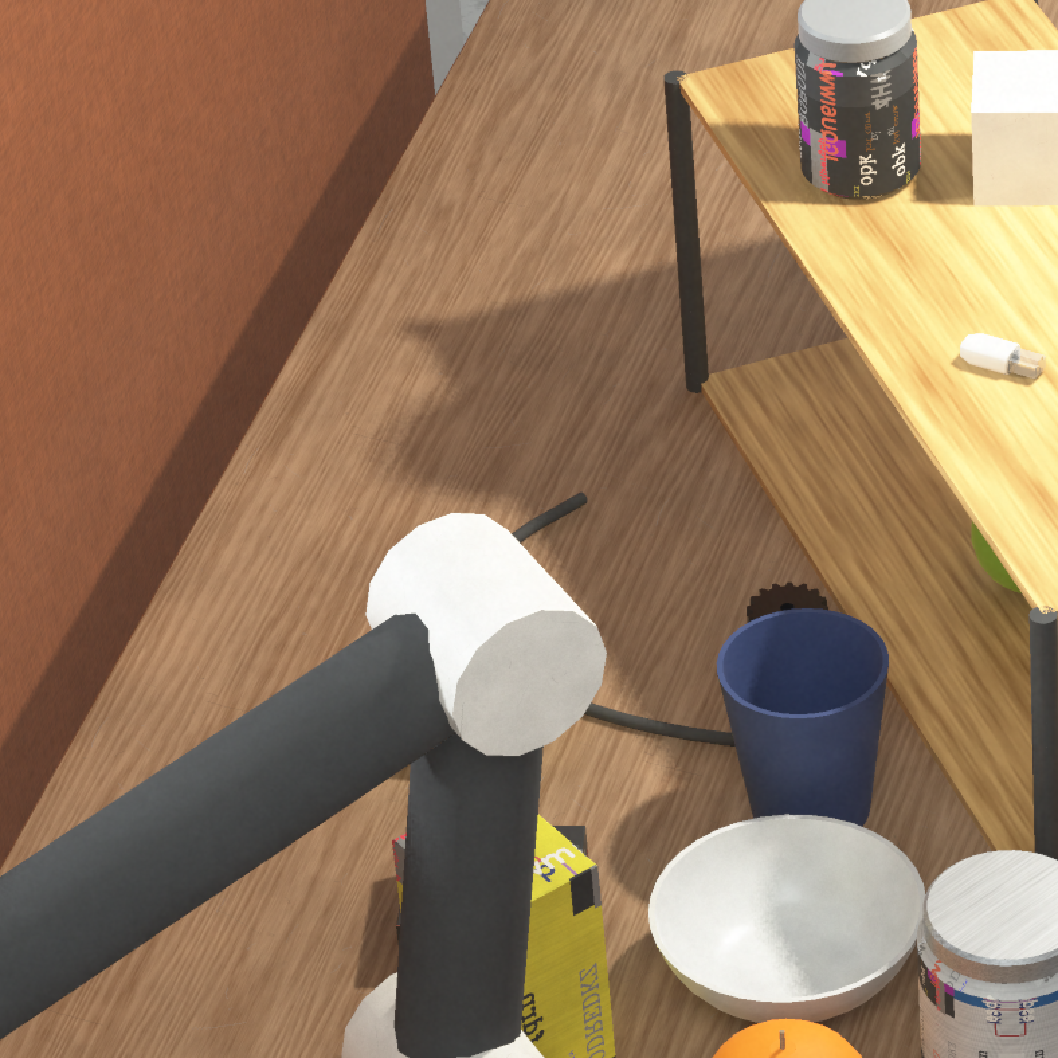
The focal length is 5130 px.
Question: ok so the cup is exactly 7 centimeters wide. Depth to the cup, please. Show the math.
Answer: Real span: about 7.0 cm (given)
Endpoints: (727, 709), (881, 720)
Span in the image = sqrt((881 - 727)^2 + (720 - 709)^2) = 154 px
Distance = focal length * real span / span in the image = 5130 * 7.0 / 154 = 233.2 cm
